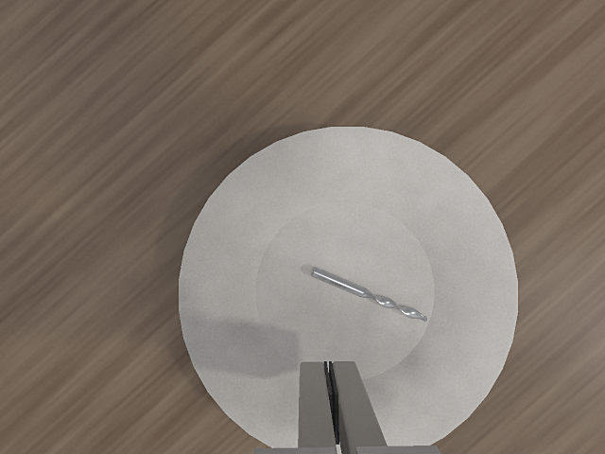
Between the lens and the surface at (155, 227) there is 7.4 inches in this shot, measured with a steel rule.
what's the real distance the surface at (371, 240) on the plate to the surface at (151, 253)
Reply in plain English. 4.7 inches
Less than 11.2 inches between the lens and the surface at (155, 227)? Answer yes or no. yes
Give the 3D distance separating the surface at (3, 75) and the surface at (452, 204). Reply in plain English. I get 9.9 inches.
